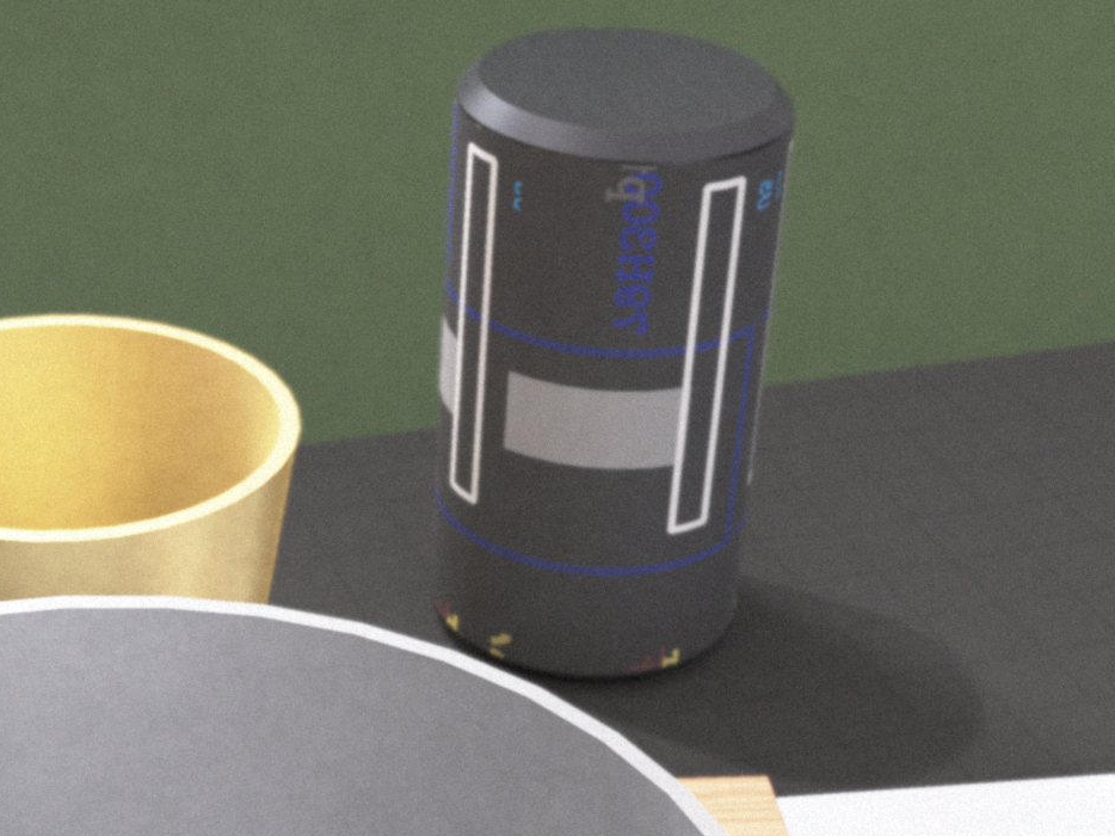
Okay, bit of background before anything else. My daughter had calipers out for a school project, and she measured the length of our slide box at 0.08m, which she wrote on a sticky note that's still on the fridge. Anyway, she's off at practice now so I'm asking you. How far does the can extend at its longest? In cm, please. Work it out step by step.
Depth ≈ 52.0 cm
Edge pixels: (555, 679), (634, 28)
Size in pixels = √((634 − 555)² + (679 − 28)²) = 656 px
Focal length ≈ 2550 px
Real size = depth × size in pixels / focal length = 52.0 × 656 / 2550 = 13.4 cm
